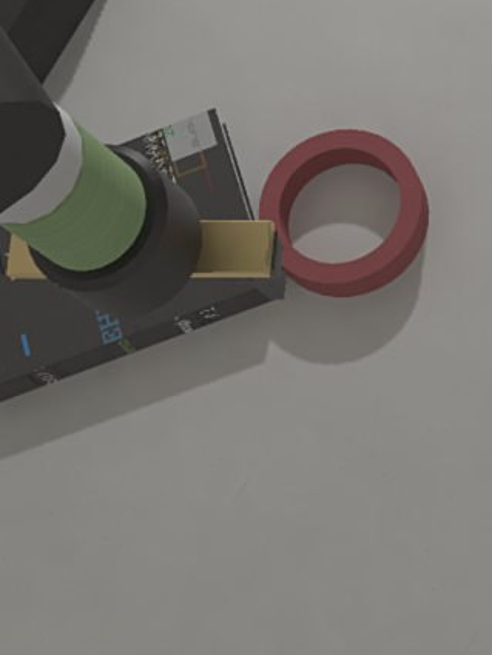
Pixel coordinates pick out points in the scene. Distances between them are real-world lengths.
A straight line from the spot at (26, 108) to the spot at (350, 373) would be 24 inches long.
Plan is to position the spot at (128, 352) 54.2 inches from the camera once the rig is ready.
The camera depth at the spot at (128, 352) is 54.6 inches.
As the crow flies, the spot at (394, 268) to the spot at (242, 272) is 16.7 inches.
